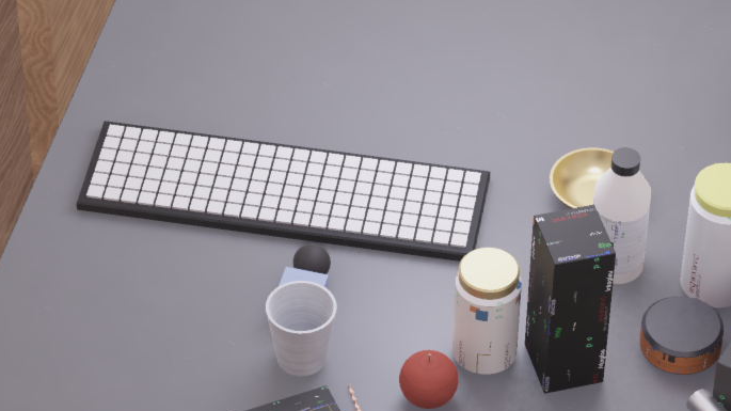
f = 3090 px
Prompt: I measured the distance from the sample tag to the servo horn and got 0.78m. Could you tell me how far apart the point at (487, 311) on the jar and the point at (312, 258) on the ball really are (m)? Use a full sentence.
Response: Between the point at (487, 311) on the jar and the point at (312, 258) on the ball, the distance is 0.23m.

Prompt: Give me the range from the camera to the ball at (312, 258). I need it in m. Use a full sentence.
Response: Along the camera's viewing axis, the ball at (312, 258) is 3.25m out.

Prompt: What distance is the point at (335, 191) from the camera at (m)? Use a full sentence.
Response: The distance from the camera to the point at (335, 191) is 3.35m.

